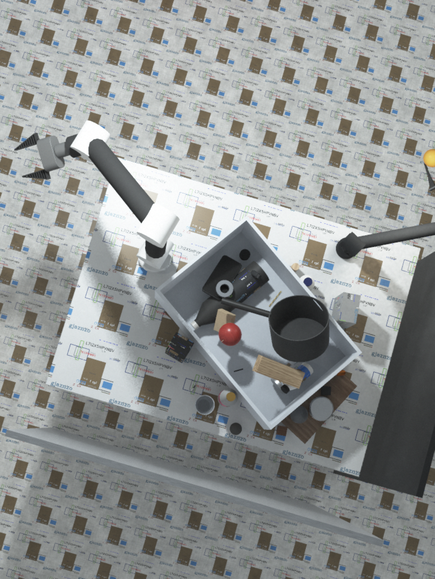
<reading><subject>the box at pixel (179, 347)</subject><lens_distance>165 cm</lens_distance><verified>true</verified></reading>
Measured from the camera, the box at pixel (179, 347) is 165 cm away.
